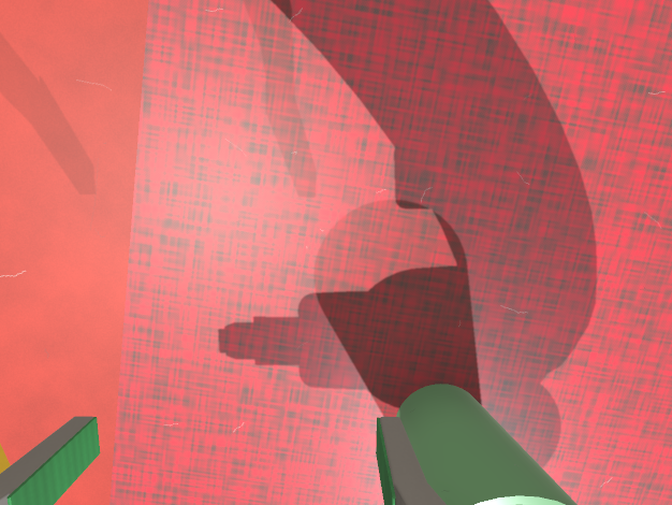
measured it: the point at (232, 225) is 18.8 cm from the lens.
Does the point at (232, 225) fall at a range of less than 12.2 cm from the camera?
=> no
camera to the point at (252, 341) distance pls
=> It's 19.8 cm away.
